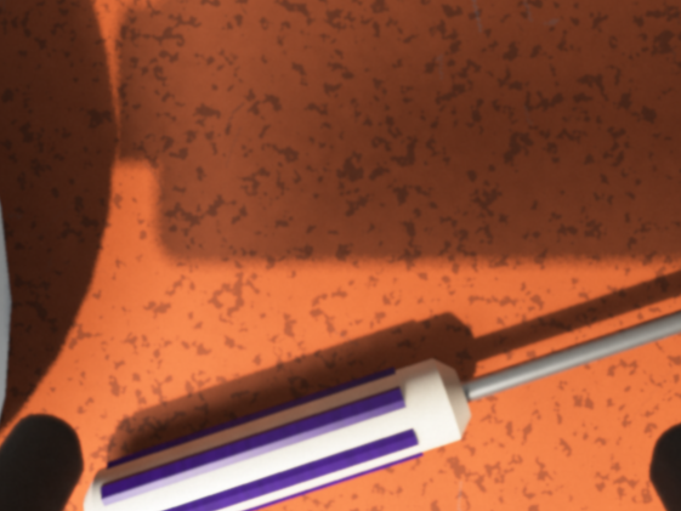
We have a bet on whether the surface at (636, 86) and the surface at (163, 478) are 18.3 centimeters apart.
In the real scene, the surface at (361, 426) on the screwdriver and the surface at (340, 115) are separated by 5.5 centimeters, point to point.
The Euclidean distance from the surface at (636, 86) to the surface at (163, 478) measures 10.8 centimeters.
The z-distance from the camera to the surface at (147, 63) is 13.5 centimeters.
